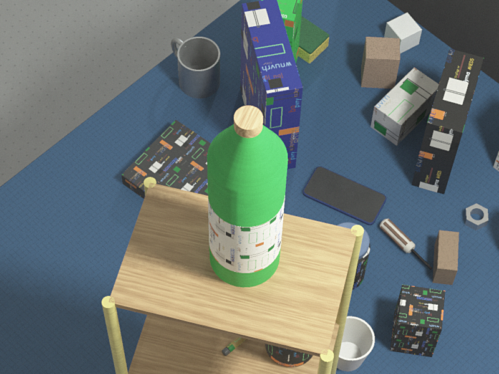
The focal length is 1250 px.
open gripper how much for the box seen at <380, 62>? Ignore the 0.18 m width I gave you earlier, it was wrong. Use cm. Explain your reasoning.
Distance ≈ 229.6 cm
Edge pixels: (362, 61), (399, 63)
Apparent size = √((399 - 362)² + (63 - 61)²) = 37 px
Actual size = distance · apparent size / focal length = 229.6 · 37 / 1250 = 6.8 cm
